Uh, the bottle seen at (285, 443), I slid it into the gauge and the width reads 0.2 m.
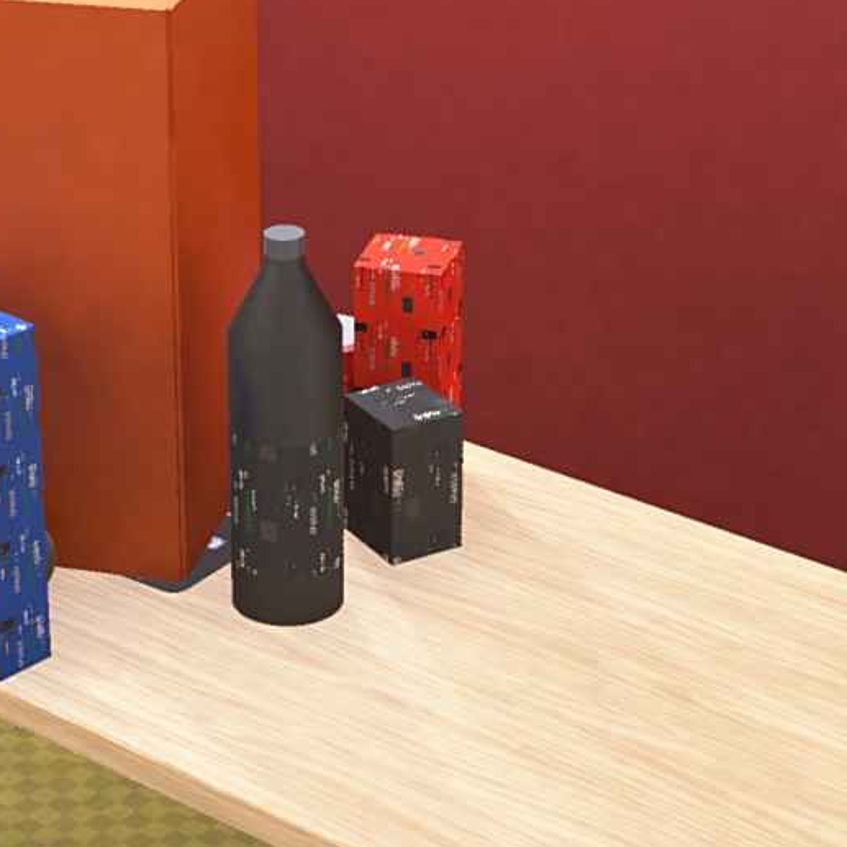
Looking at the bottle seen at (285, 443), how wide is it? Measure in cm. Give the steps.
Physical size ≈ 20.0 cm (your figure)
So the width is 20.0 cm.
